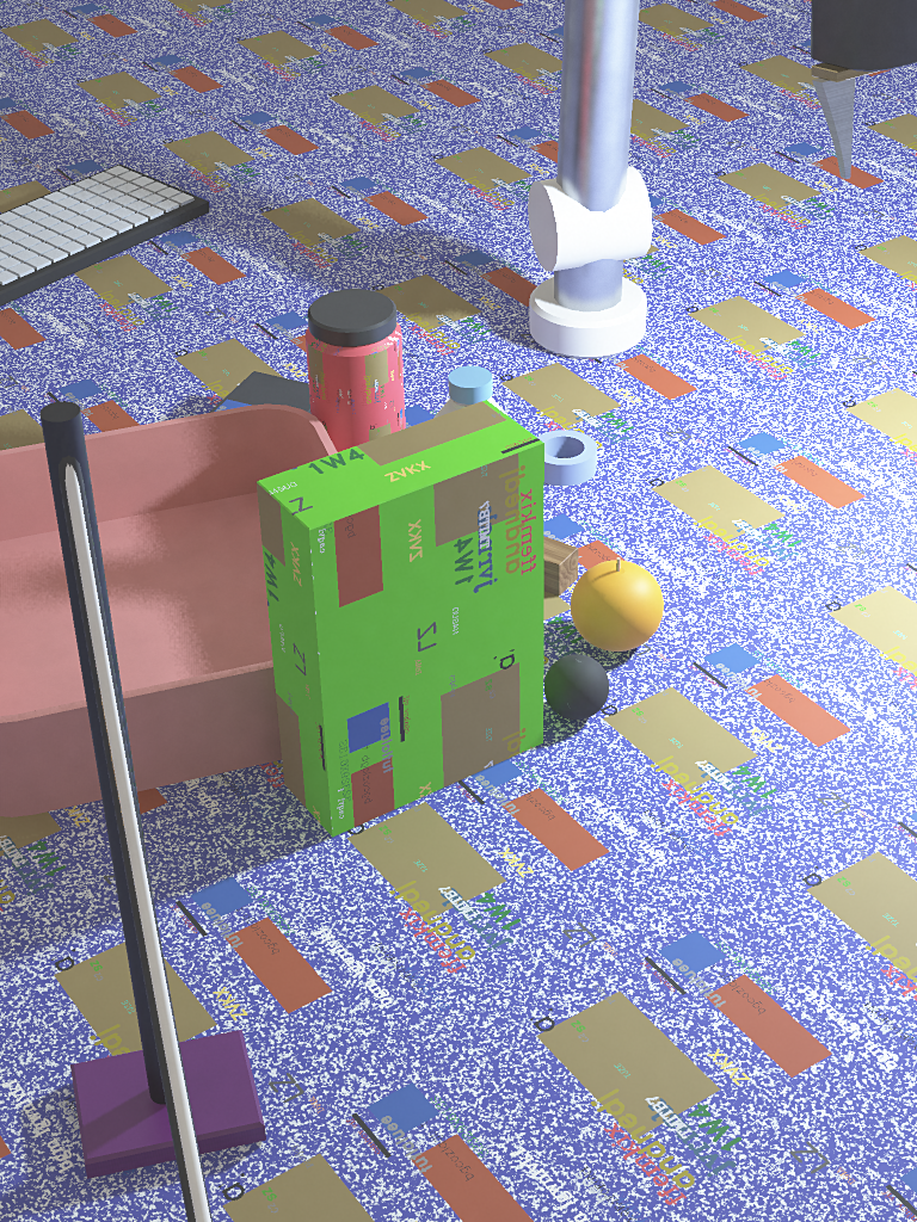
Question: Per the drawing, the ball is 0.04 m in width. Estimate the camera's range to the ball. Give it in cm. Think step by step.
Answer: Real span = 4.0 cm (given)
Edge pixels: (543, 686), (608, 686)
Apparent span = 608 - 543 = 65 px
Focal length ≈ 2110 px
Depth = focal length · real span / apparent span = 2110 · 4.0 / 65 = 129.8 cm
